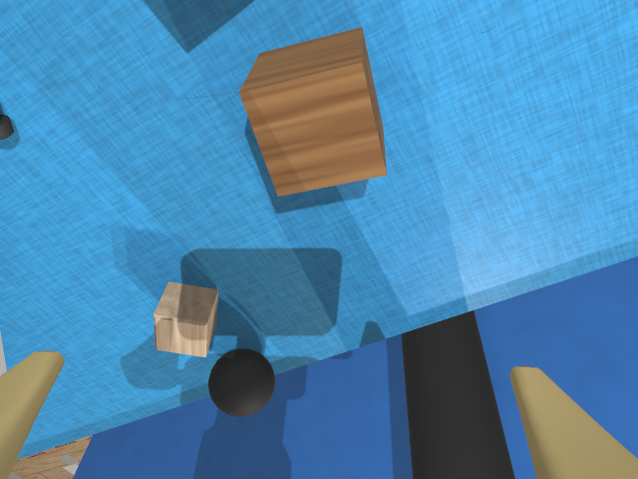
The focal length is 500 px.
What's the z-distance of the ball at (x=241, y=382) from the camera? 12.2 in
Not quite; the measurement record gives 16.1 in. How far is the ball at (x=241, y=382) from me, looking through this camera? 16.1 in
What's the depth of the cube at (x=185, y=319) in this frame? 14.9 in
